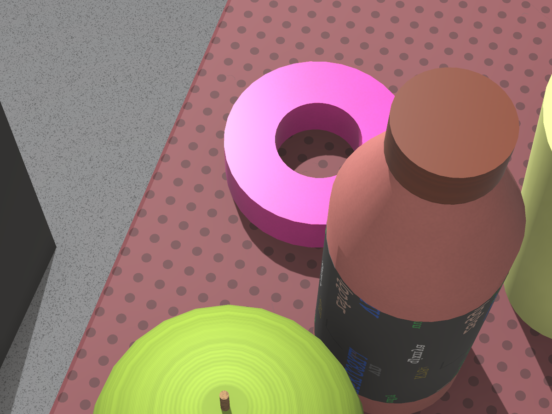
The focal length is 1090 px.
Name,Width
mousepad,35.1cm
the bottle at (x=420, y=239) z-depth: 26.8cm.
